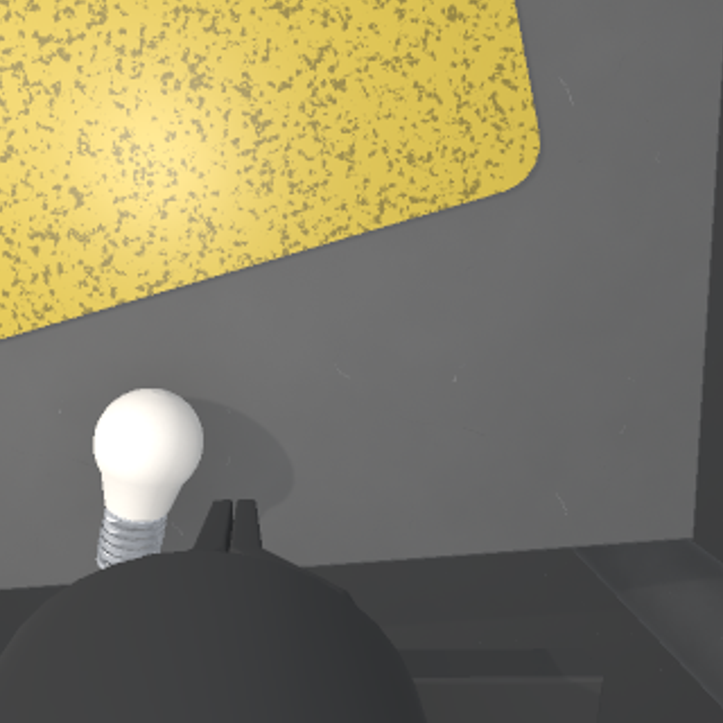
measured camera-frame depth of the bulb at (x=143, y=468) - 7.5 inches.
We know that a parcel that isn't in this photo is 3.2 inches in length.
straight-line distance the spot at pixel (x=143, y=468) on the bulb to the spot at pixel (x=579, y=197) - 7.8 inches.
